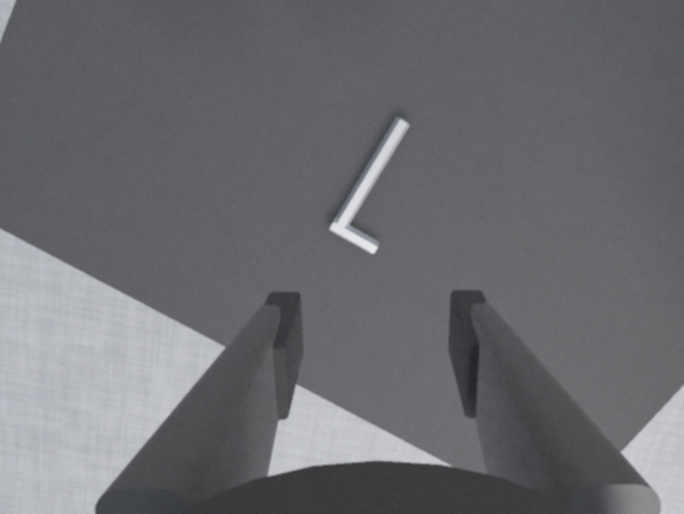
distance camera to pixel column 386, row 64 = 0.22 m
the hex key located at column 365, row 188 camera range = 0.24 m
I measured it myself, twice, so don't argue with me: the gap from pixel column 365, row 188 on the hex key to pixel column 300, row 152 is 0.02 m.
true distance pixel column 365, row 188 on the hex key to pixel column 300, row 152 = 0.02 m
